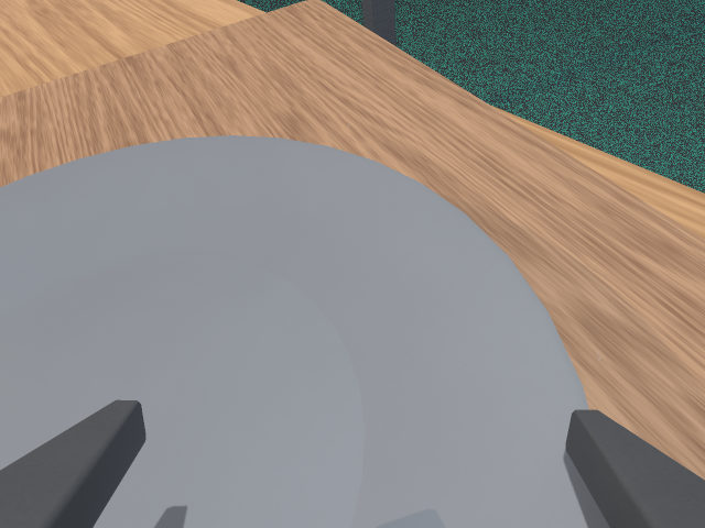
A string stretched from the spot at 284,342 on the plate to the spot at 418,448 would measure 5.6 centimetres.
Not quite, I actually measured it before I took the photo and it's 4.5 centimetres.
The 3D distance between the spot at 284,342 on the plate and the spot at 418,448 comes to 4.5 centimetres.
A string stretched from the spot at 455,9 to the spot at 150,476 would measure 199.8 centimetres.
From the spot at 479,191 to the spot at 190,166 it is 10 centimetres.
